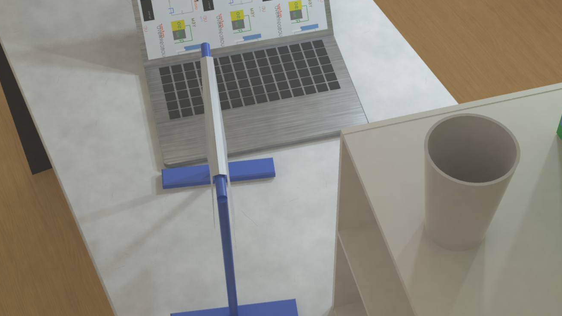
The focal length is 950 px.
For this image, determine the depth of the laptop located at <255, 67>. 1479 millimetres
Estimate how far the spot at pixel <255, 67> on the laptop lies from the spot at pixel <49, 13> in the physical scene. 376 millimetres
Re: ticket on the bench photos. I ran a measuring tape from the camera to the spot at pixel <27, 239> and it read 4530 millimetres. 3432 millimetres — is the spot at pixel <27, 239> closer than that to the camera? no
